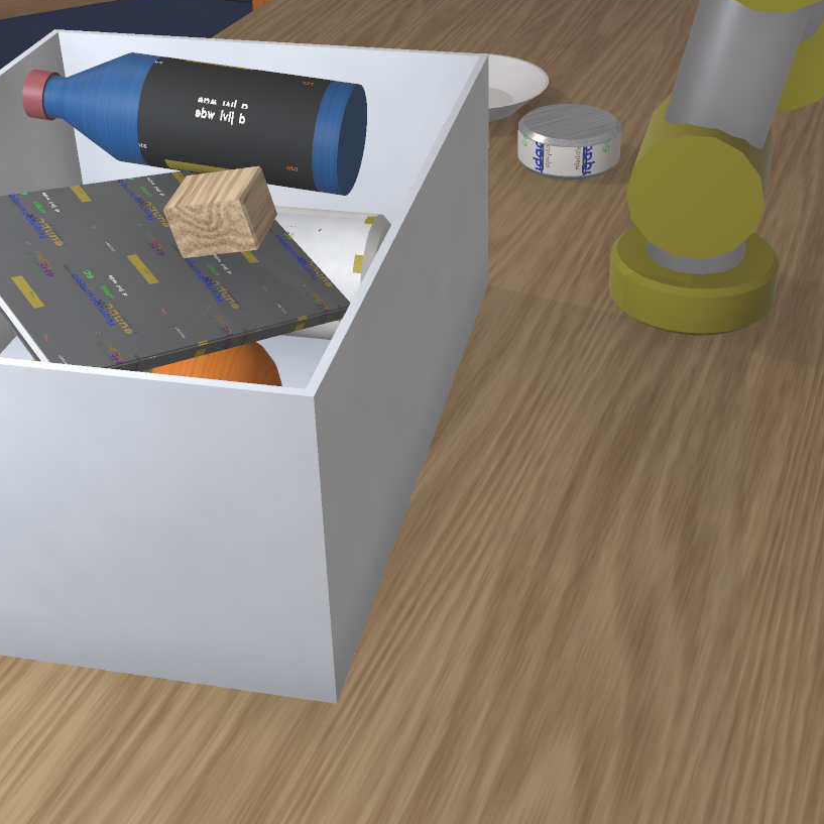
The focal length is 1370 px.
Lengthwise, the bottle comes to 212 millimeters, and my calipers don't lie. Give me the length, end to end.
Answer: 212 millimeters.
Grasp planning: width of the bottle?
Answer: 65 millimeters.
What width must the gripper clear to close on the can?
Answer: 82 millimeters.
